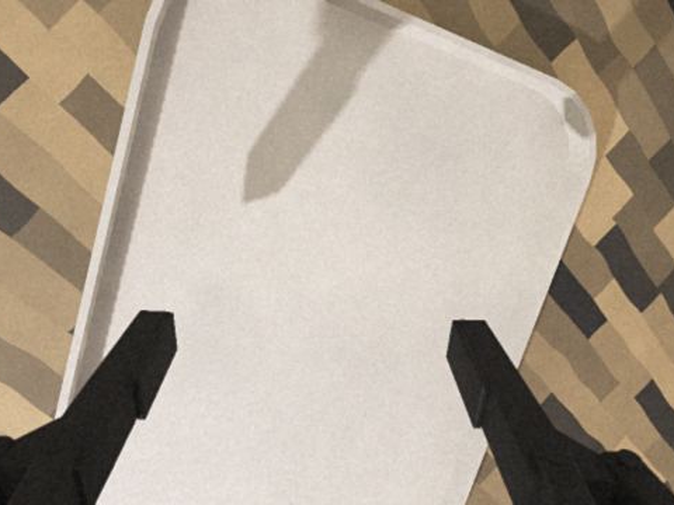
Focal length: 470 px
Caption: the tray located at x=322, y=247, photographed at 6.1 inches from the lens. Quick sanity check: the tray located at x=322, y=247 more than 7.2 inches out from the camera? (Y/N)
N
